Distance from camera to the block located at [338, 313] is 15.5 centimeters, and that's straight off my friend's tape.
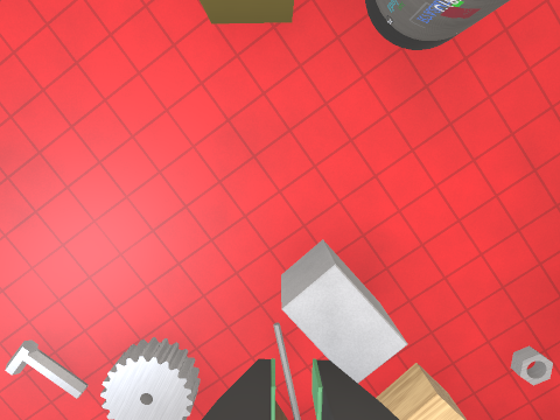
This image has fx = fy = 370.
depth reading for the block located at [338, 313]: 15.5 centimeters
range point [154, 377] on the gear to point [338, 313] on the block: 10.5 centimeters
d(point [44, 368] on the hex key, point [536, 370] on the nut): 27.1 centimeters
